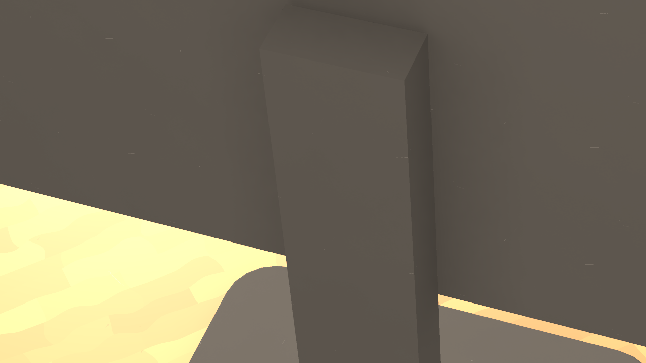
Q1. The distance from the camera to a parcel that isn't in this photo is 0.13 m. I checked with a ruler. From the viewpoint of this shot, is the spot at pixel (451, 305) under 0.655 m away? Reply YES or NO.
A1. NO

